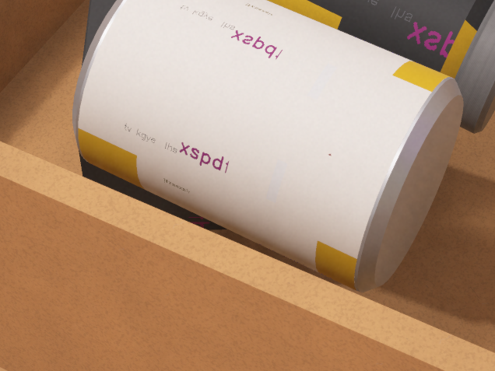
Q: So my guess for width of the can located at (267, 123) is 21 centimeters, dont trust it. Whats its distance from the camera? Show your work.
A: Real span ~ 7.1 cm
Endpoints: (219, 224), (305, 17)
Span in pixels = sqrt((305 - 219)**2 + (224 - 17)**2) = 224 px
Focal length ~ 1400 px
Depth = focal length * real span / span in pixels = 1400 * 7.1 / 224 = 44.4 cm
